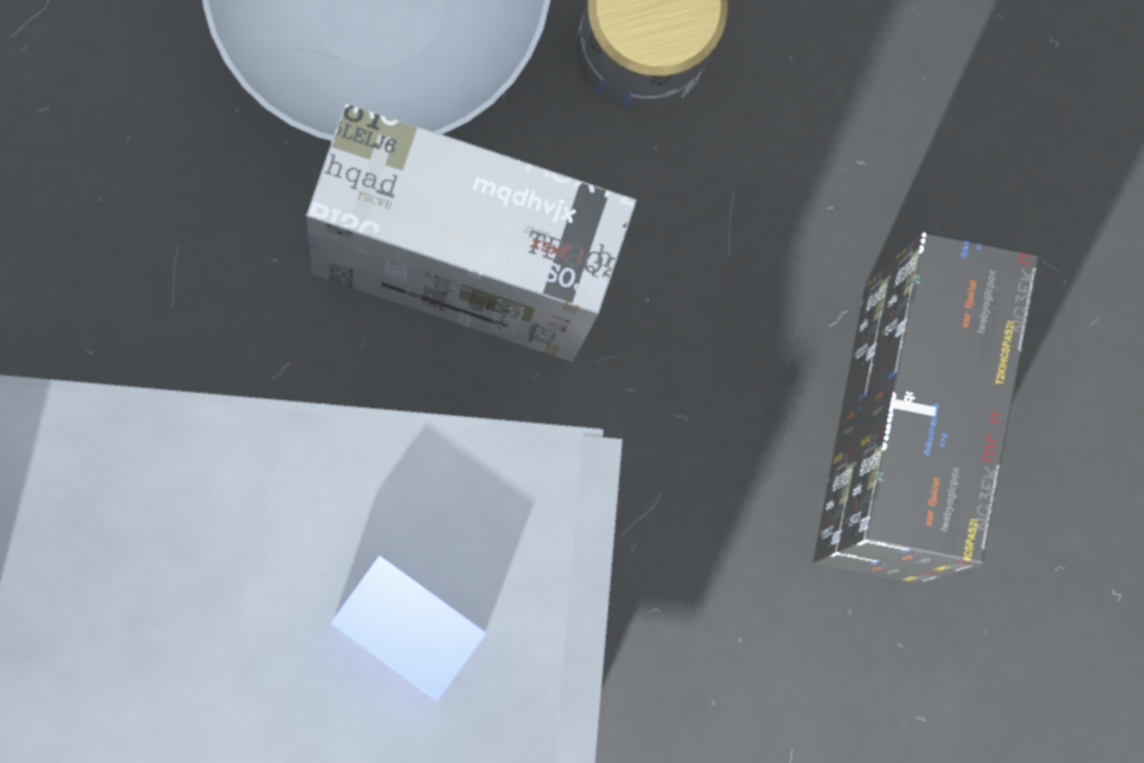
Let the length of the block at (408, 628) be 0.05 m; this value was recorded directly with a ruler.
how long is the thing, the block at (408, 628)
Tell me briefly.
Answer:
0.05 m, as you mentioned.
